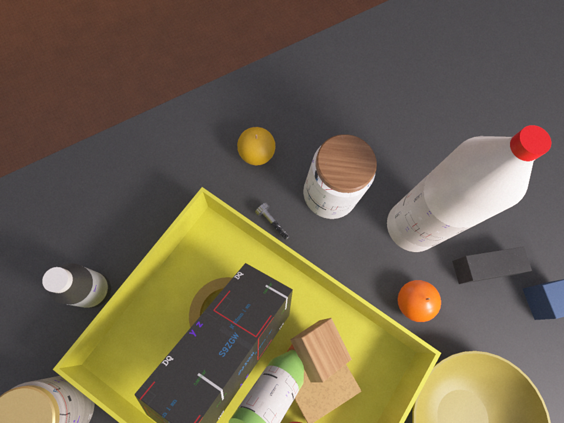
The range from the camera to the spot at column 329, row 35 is 78.2 centimeters.
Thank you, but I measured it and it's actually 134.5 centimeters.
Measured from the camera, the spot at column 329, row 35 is 134.5 centimeters away.
